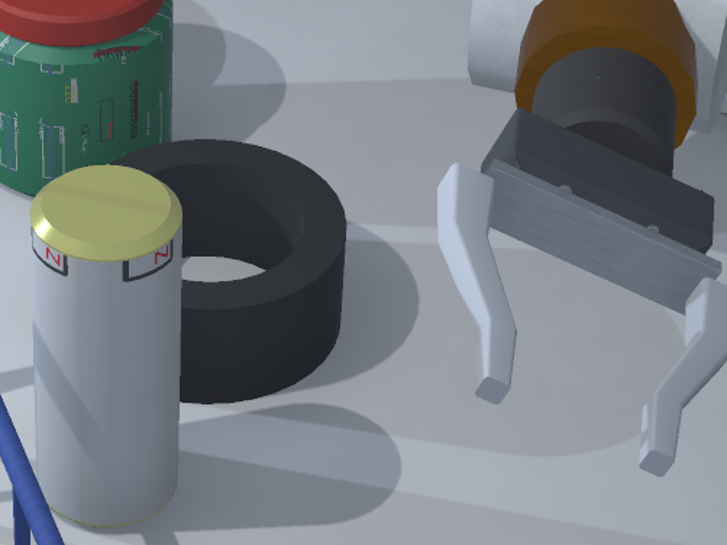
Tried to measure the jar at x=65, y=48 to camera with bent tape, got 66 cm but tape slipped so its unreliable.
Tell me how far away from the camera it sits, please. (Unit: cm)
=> 116.6
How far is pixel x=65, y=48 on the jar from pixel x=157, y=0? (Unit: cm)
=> 4.4
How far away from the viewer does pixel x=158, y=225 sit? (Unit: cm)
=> 99
